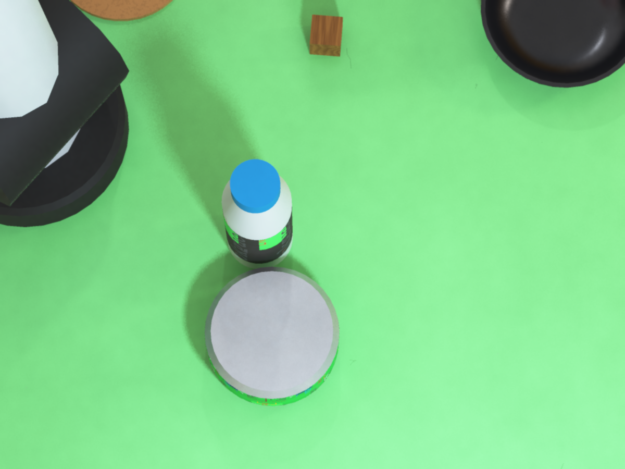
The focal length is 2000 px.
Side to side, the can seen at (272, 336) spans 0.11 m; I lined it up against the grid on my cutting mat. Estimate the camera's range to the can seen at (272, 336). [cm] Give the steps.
True size: about 11.0 cm (given)
Opposite edges: (204, 336), (338, 336)
Size in pixels = 338 - 204 = 134 px
Distance = focal length * true size / size in pixels = 2000 * 11.0 / 134 = 164.2 cm
